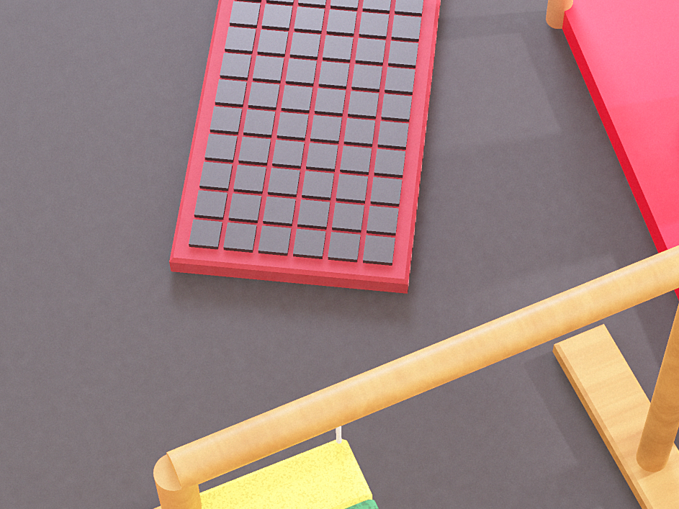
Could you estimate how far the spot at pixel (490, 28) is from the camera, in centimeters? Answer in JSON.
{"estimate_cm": 112.5}
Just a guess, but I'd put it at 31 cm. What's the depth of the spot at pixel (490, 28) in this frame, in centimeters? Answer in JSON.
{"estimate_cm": 112.5}
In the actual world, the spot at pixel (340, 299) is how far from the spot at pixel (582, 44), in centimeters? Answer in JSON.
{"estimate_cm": 21.3}
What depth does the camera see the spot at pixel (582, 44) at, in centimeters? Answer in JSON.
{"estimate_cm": 109.7}
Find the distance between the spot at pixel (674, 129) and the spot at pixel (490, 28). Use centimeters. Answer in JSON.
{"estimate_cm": 13.2}
